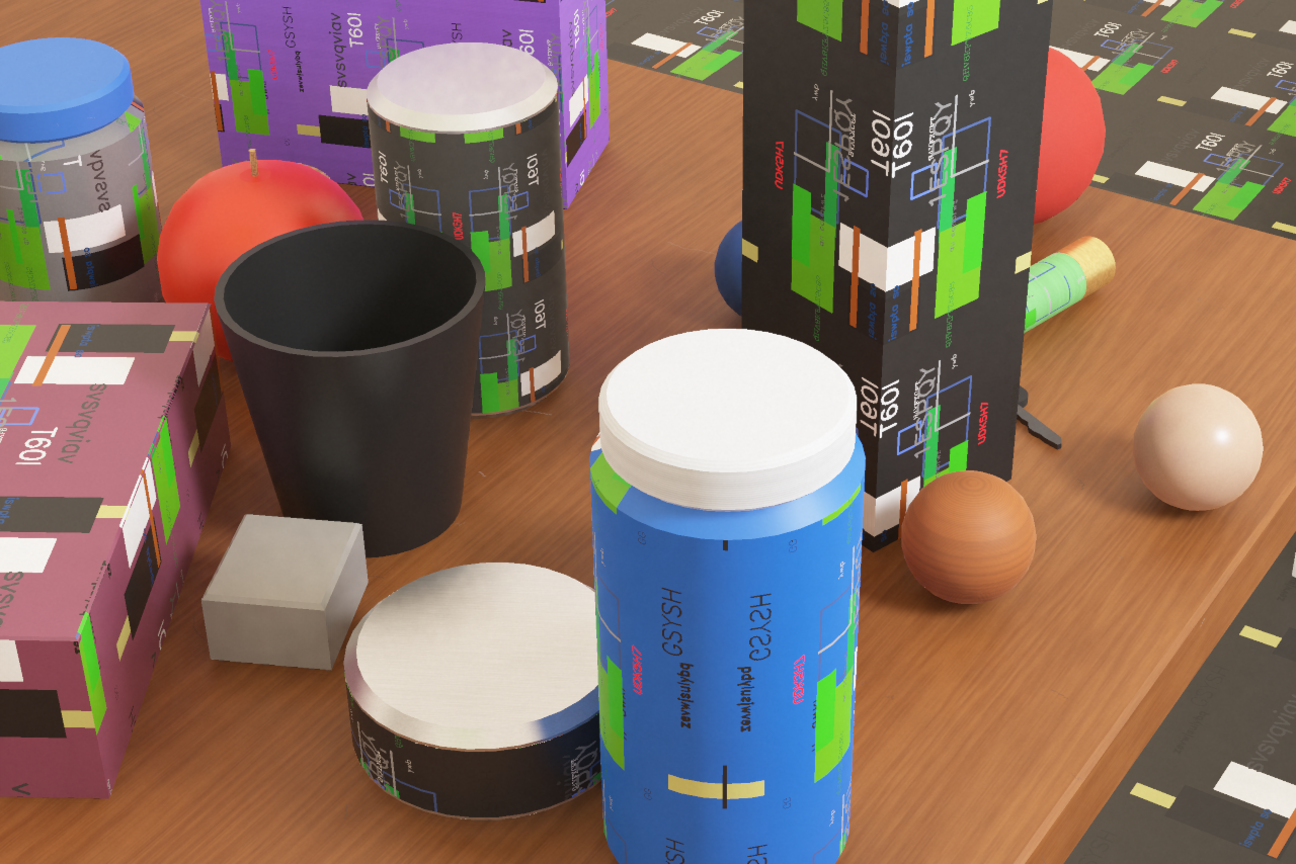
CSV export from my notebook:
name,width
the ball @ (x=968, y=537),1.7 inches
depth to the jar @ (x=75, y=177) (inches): 34.4
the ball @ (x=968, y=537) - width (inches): 1.7
